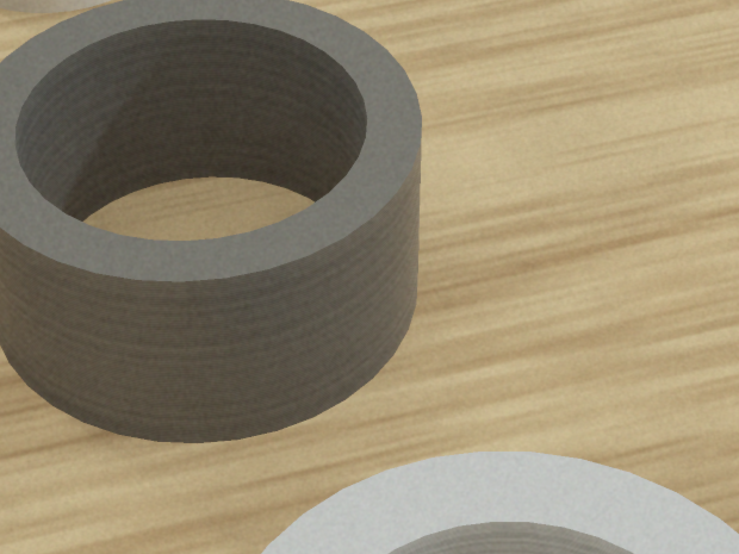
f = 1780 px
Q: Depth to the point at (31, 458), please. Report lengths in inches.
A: 14.8 inches.
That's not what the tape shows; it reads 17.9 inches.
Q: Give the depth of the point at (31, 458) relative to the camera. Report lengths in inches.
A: 17.9 inches.
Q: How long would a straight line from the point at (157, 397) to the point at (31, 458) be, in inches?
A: 1.5 inches.
